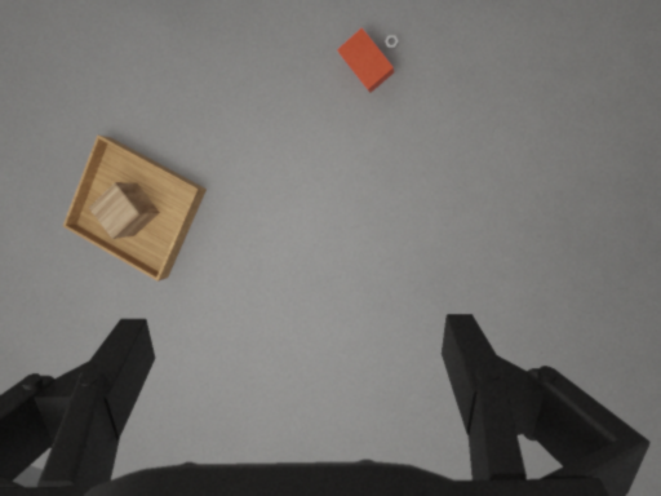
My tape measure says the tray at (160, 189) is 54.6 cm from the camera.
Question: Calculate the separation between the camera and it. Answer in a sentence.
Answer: The distance between the lens and the tray at (160, 189) is 54.6 cm.

